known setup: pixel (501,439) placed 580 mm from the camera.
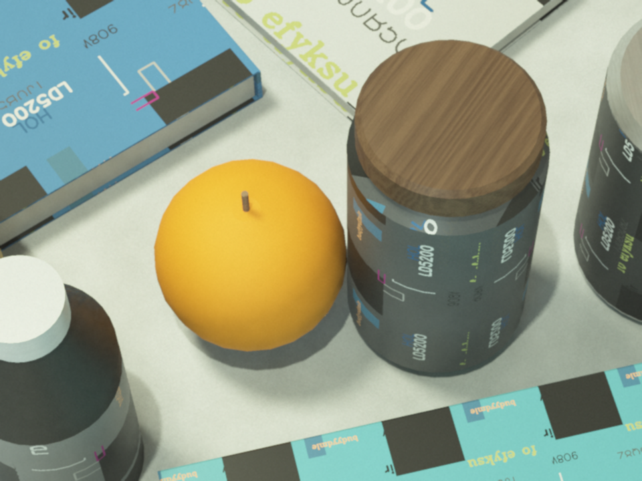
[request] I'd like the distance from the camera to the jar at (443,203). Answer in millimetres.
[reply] 551 mm
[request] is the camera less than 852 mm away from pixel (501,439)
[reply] Yes
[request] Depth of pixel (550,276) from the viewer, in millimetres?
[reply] 675 mm
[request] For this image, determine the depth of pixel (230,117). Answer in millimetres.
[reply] 714 mm
